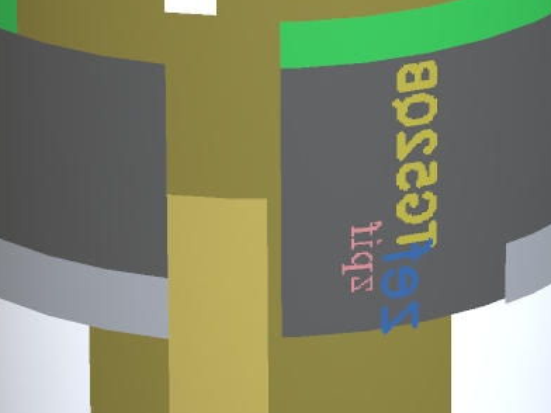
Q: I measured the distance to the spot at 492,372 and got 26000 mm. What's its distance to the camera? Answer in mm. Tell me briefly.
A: 26000 mm can't be right. It looks like about 912 mm.
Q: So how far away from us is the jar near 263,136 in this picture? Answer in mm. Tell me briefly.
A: The camera is 889 mm from the jar near 263,136.
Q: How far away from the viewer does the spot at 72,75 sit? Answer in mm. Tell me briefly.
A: Around 892 mm.
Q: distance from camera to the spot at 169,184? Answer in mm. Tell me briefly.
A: Its depth is about 893 mm.
